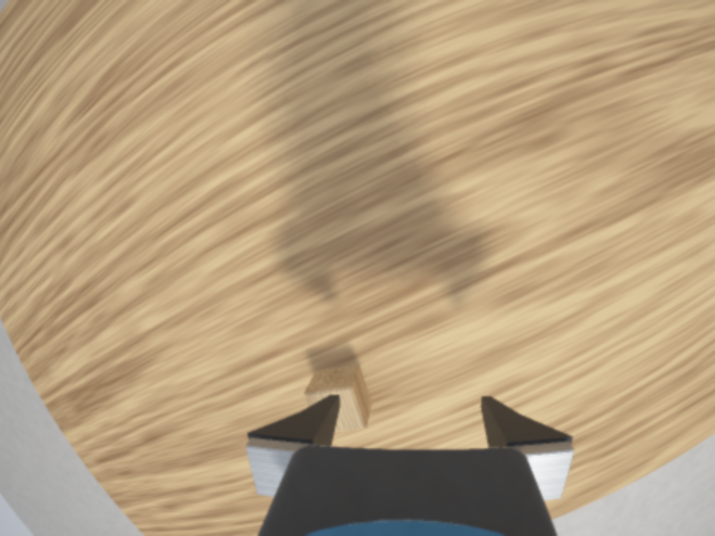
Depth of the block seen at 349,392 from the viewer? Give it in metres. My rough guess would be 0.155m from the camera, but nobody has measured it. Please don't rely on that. 0.207m
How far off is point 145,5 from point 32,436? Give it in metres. 2.825m
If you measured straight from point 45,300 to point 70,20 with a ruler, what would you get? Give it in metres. 0.235m
